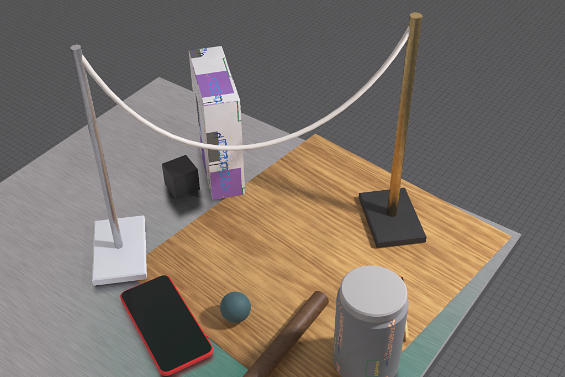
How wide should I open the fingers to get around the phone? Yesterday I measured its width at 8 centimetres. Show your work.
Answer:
True size = 8.0 cm, as given
There's nothing to calculate: the width is 8.0 cm.
